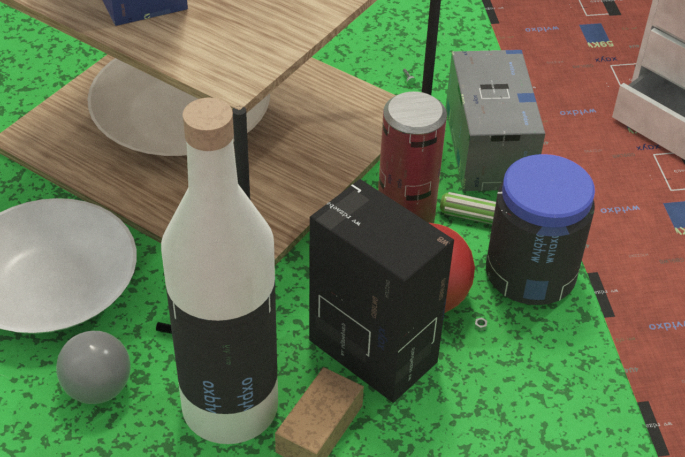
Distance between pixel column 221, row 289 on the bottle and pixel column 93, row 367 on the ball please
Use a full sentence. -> From pixel column 221, row 289 on the bottle to pixel column 93, row 367 on the ball it is 172 millimeters.
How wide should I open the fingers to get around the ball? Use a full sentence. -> The ball has a width of 56 millimeters.
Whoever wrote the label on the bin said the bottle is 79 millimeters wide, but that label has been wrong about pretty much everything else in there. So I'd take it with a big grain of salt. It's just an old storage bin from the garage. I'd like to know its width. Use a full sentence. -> For the bottle, the width is 73 millimeters.
